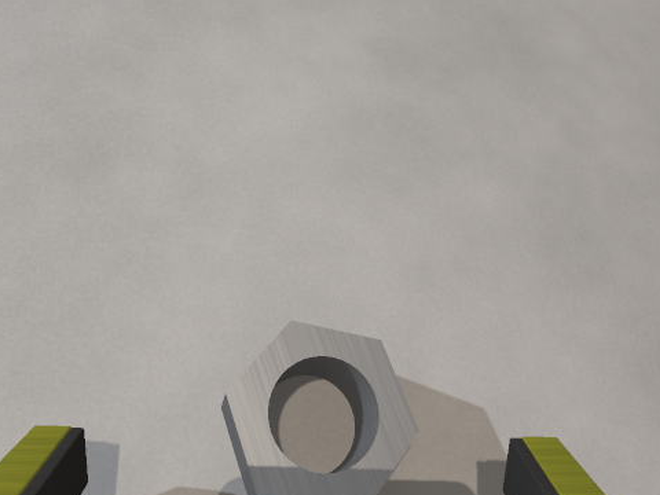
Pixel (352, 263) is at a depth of 13cm.
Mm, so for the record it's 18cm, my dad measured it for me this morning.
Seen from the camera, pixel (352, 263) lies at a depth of 18cm.
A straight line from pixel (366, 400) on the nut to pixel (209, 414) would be 4cm long.
